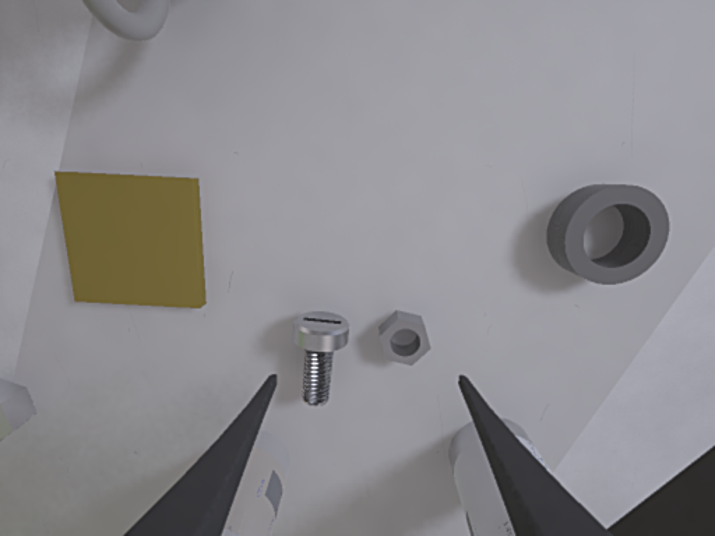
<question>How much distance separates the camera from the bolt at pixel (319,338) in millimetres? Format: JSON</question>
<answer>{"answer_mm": 181}</answer>
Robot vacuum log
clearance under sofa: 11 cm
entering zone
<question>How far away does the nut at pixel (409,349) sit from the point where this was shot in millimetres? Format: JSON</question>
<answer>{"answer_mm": 207}</answer>
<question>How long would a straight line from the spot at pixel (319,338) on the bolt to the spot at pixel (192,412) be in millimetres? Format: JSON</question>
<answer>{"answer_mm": 114}</answer>
